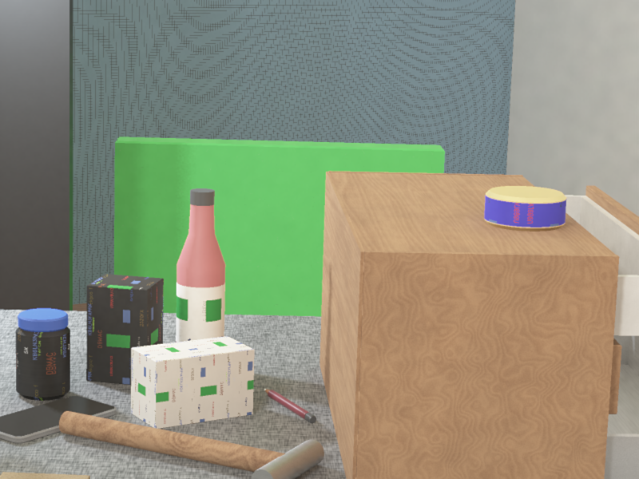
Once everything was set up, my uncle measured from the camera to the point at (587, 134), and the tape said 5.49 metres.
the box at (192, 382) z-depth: 1.86 metres
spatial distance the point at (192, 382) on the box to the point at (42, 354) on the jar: 0.2 metres
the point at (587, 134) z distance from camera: 5.49 metres
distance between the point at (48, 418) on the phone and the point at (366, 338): 0.45 metres
